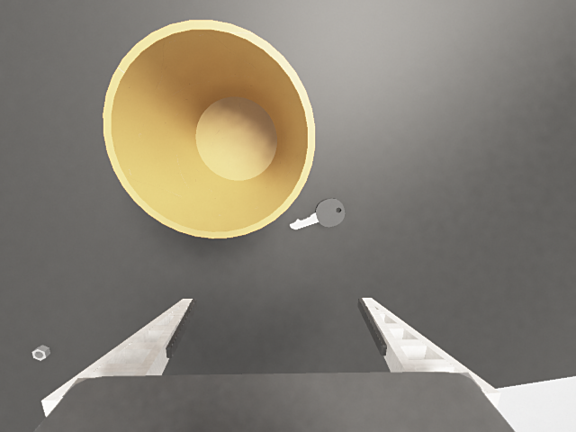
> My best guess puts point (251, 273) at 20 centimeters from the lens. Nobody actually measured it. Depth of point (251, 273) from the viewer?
21.7 centimeters
